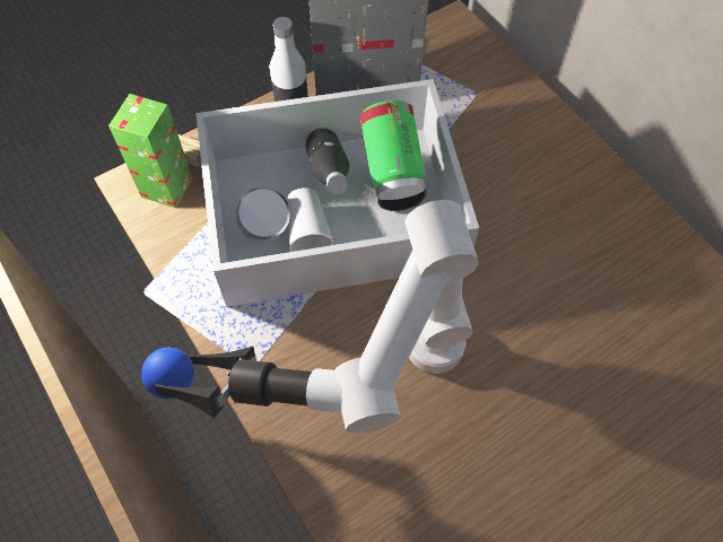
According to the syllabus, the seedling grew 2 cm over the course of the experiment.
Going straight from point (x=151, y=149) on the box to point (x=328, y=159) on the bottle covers 27 cm.
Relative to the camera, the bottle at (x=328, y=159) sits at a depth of 116 cm.
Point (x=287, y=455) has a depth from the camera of 109 cm.
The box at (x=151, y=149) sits 115 cm from the camera.
